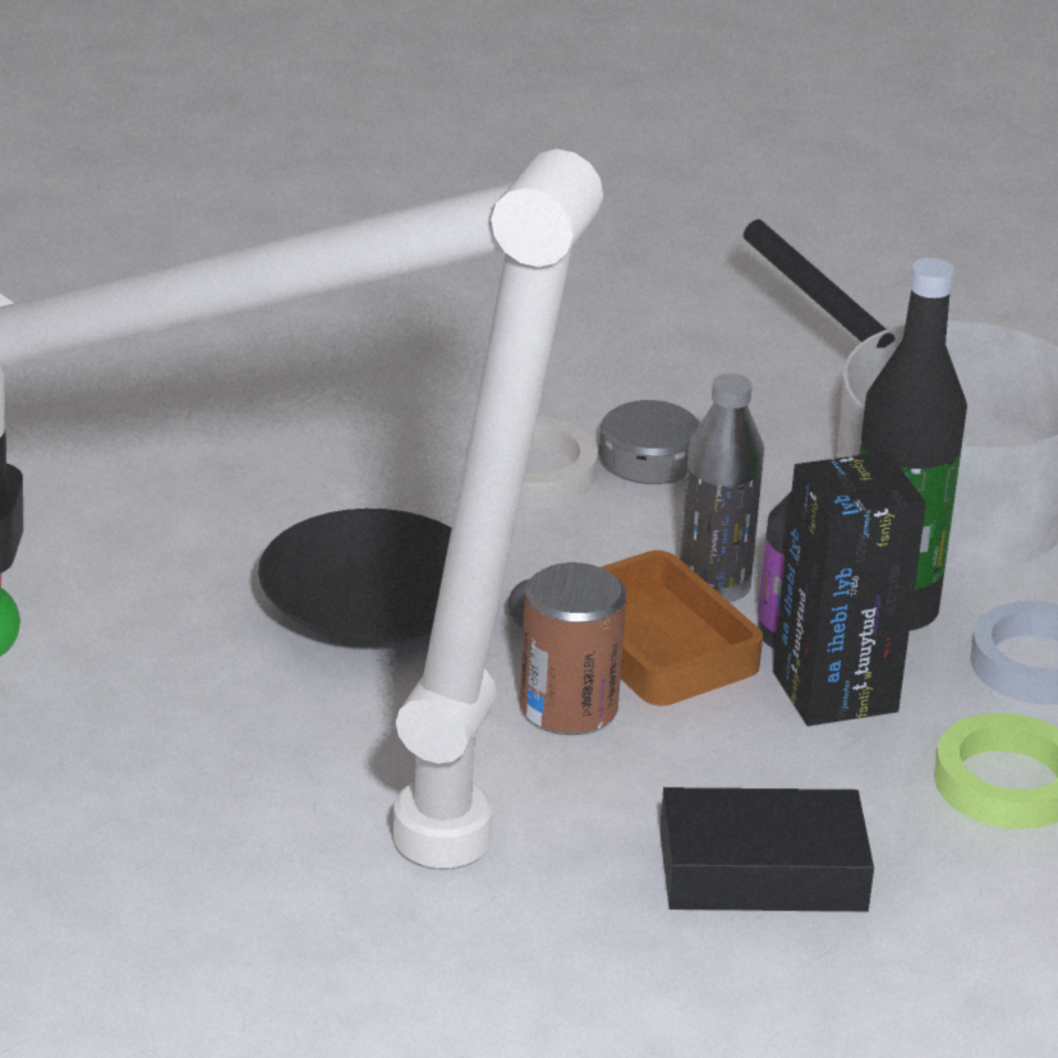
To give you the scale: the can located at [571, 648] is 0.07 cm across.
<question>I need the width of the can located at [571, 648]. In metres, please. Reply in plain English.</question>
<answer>That 0.07 cm doesn't fit this picture. I'd estimate 0.07 metres.</answer>
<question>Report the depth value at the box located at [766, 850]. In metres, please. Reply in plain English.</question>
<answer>Looks like 2.28 metres.</answer>
